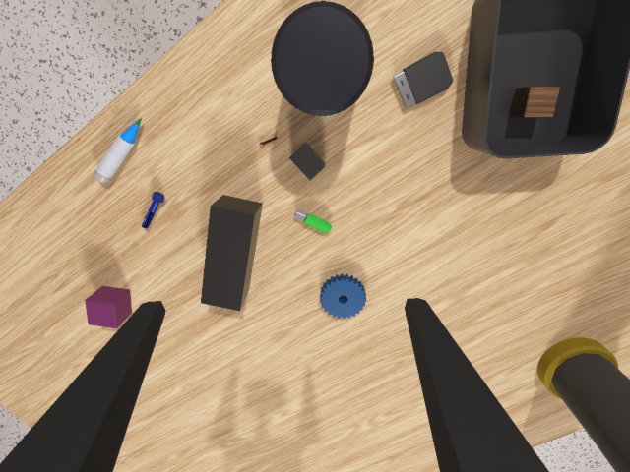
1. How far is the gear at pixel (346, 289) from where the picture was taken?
Roughly 0.42 meters
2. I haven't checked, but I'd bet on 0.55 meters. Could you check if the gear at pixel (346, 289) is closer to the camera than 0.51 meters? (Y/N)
Y
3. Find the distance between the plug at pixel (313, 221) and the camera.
Roughly 0.39 meters
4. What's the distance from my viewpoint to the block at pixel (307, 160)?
Roughly 0.35 meters
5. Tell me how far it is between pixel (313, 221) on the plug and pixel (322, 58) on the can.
Roughly 0.18 meters
